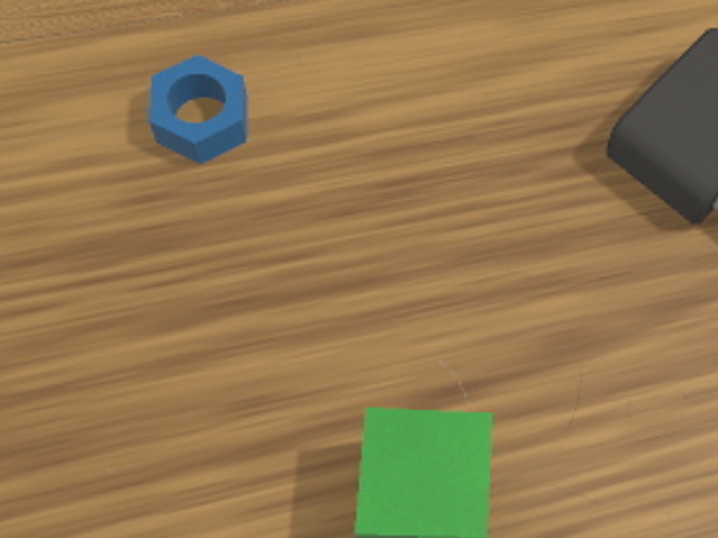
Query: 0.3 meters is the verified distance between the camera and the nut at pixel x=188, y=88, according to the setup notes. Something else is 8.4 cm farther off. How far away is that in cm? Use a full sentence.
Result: Going by the figure you gave, it's 38.4 cm.
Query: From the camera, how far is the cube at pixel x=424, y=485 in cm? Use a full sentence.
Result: The z-distance from the camera to the cube at pixel x=424, y=485 is 24.4 cm.
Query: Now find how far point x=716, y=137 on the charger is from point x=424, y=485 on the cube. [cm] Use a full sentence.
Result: A string stretched from point x=424, y=485 on the cube to point x=716, y=137 on the charger would measure 10.2 cm.
